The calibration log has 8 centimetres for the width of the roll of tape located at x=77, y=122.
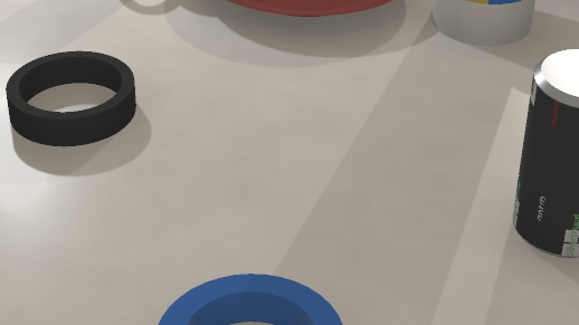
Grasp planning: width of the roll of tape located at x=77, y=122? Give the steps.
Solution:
Physical size = 8.0 cm (from the question)
So the width is 8.0 cm.
